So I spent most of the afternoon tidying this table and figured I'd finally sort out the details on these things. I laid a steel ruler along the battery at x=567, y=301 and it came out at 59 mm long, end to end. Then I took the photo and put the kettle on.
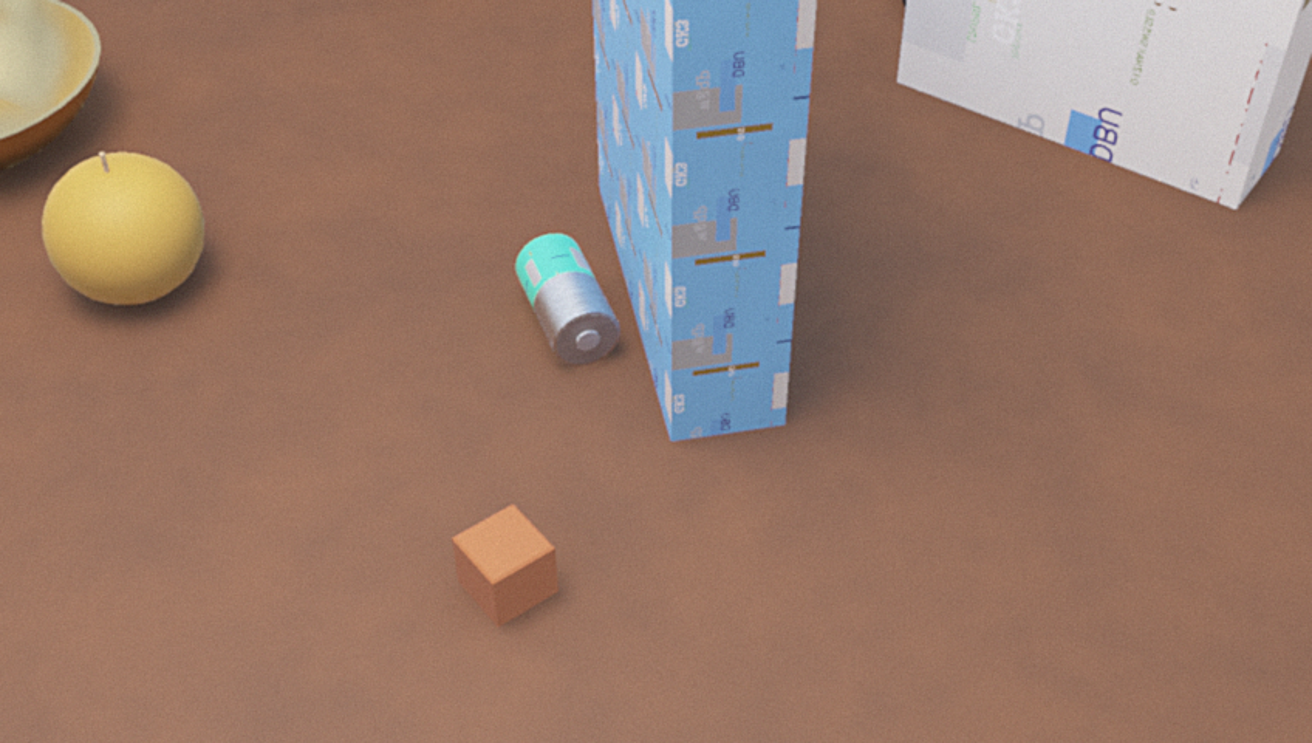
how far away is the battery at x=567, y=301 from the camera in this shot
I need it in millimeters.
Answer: 630
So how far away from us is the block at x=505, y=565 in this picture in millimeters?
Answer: 535
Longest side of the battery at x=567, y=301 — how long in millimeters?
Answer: 59
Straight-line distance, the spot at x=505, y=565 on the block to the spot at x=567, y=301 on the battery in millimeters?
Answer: 135
